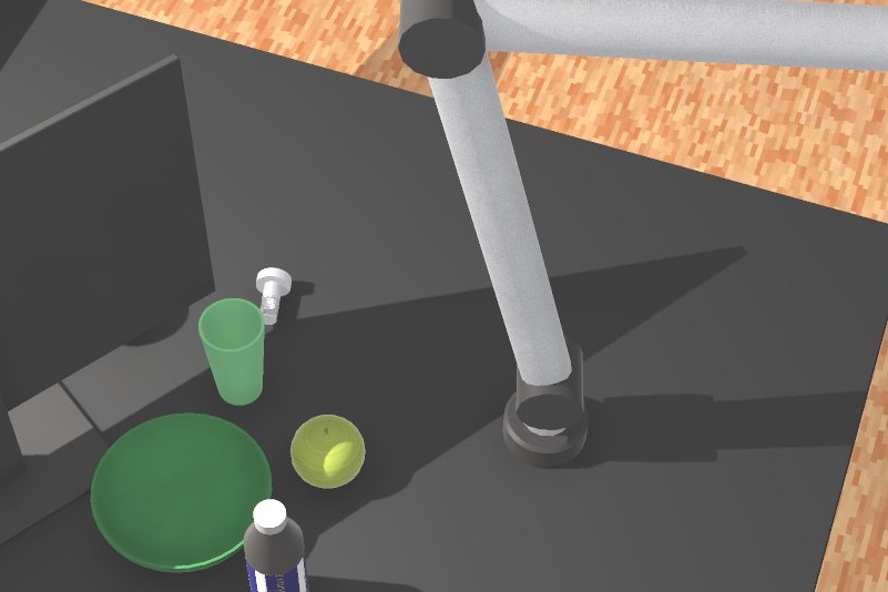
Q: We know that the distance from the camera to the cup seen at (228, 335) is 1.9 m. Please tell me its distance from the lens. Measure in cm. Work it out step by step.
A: Distance from the camera = 190.0 cm (given)
No estimate is needed, so the answer is 190.0 cm.
